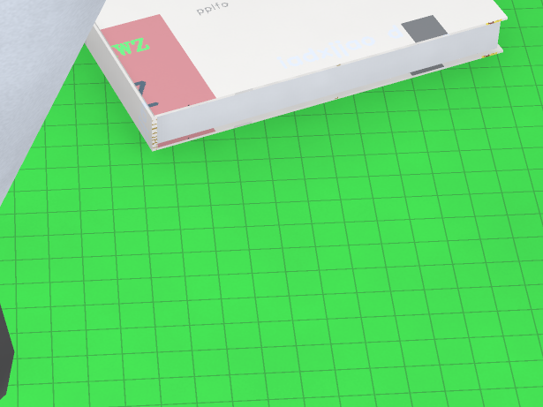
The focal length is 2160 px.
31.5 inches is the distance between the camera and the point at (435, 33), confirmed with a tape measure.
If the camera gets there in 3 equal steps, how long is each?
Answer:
10.5 inches
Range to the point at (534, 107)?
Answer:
About 31.4 inches
